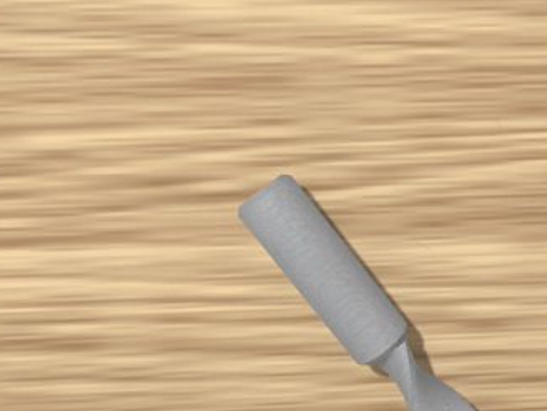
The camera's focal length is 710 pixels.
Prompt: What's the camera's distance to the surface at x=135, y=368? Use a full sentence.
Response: The surface at x=135, y=368 sits 14.5 centimetres from the camera.

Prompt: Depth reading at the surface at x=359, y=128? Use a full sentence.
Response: In camera coordinates, the surface at x=359, y=128 has a depth of 13.4 centimetres.

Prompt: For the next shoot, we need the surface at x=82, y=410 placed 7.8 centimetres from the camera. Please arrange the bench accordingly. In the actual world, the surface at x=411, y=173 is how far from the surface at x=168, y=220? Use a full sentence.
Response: Going straight from the surface at x=411, y=173 to the surface at x=168, y=220 covers 4.7 centimetres.

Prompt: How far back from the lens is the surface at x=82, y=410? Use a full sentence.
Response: The distance between the lens and the surface at x=82, y=410 is 14.8 centimetres.

